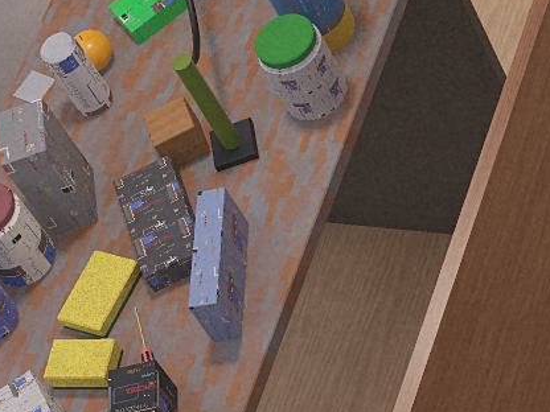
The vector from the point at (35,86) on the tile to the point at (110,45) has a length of 0.13 metres.
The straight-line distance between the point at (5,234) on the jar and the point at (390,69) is 0.78 metres.
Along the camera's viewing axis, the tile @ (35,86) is 3.41 metres out.
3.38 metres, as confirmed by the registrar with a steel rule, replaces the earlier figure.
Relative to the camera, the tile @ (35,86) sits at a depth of 3.38 metres.
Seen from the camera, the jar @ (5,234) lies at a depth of 3.09 metres.
